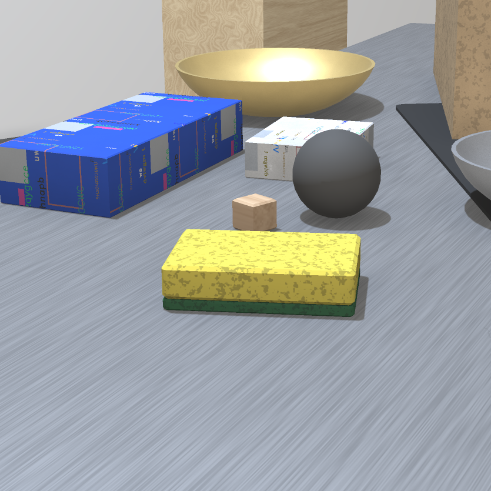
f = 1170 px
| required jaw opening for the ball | 6 cm |
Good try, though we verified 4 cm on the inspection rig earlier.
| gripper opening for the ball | 4 cm |
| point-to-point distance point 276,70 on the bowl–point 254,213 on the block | 33 cm |
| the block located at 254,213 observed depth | 52 cm |
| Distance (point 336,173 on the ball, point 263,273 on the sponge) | 11 cm |
